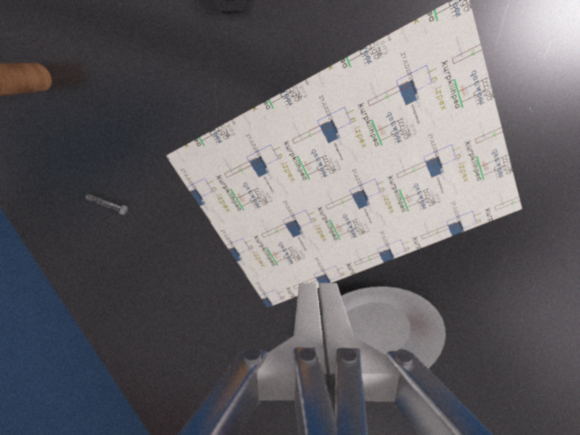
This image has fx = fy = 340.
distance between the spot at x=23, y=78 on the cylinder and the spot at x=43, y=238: 0.184 m.
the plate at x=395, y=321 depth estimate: 0.409 m.
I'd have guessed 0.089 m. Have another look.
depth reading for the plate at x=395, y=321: 0.409 m.
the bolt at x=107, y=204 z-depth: 0.353 m.
